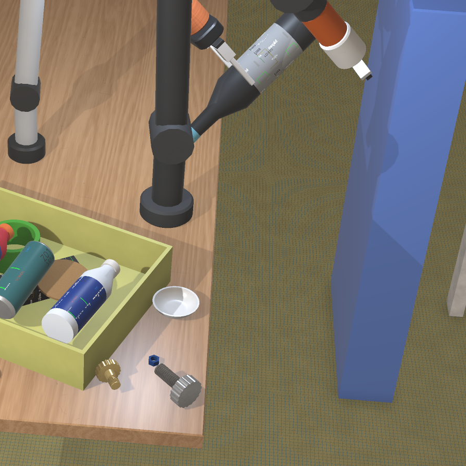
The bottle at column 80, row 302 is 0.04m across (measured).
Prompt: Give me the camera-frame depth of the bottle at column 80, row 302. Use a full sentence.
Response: Along the camera's viewing axis, the bottle at column 80, row 302 is 1.37m out.

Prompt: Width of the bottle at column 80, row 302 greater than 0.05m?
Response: No.

